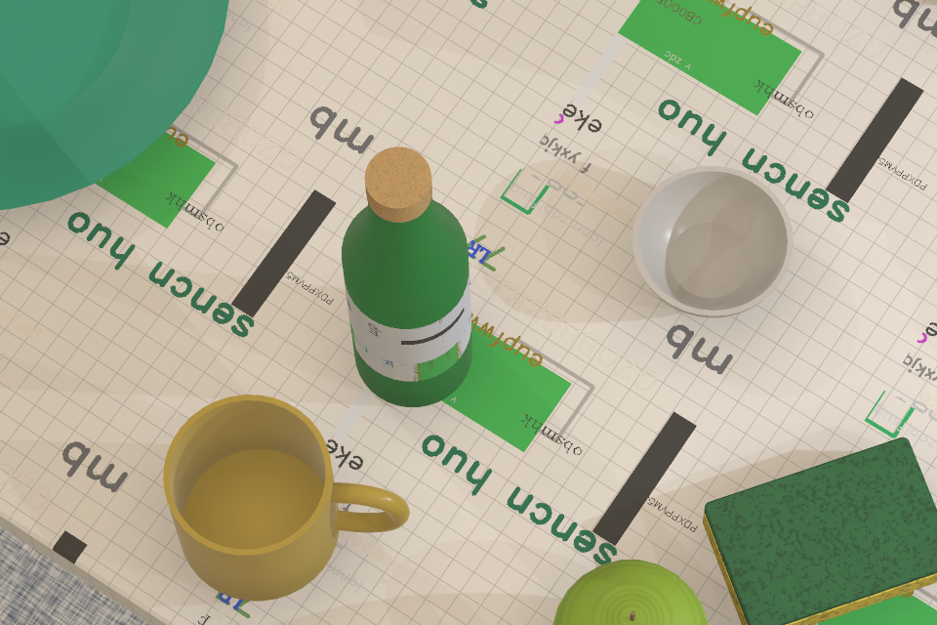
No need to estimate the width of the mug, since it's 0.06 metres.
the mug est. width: 0.06 metres
